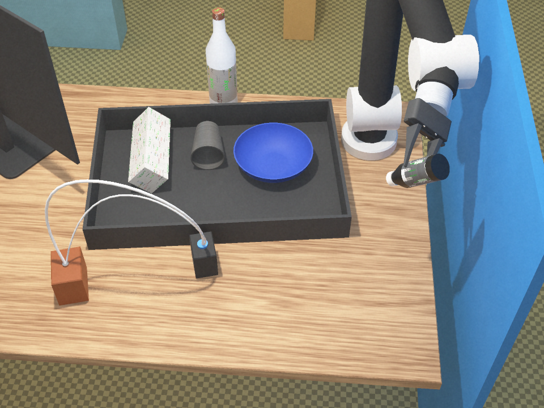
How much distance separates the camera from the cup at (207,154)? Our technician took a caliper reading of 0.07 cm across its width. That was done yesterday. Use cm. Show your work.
0.07 cm can't be right, so I'll go by the picture.
Actual size ~ 7.2 cm
Edge pixels: (192, 145), (222, 145)
Apparent size = 222 - 192 = 30 px
Focal length ~ 750 px
Depth = focal length * actual size / apparent size = 750 * 7.2 / 30 = 180.0 cm
